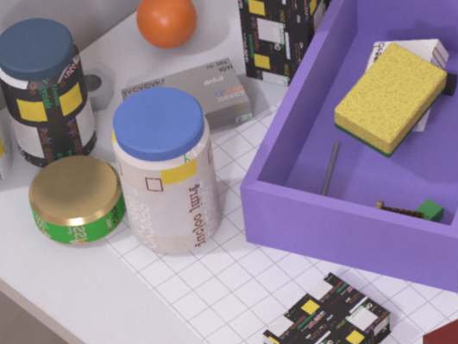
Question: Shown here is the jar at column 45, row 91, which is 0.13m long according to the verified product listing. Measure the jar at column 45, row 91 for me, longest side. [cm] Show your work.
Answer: True size = 13.0 cm (from the question)
Answer: 13.0 cm
